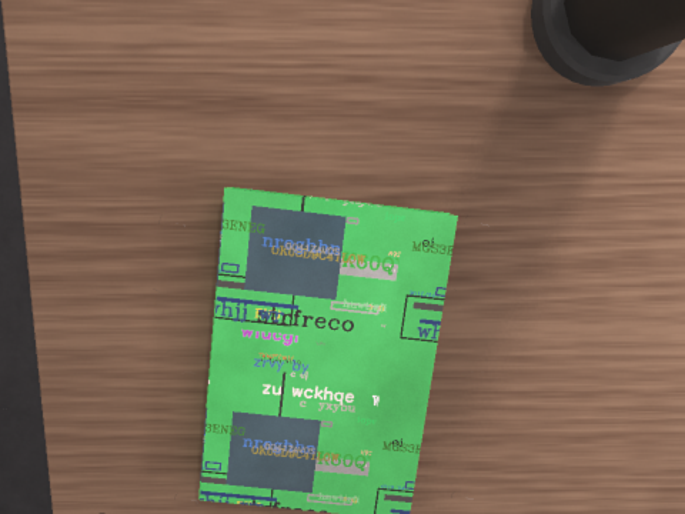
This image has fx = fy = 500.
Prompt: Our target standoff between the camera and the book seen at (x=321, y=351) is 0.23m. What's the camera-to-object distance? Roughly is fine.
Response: 0.32m

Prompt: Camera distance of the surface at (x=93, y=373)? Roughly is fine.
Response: 0.34m

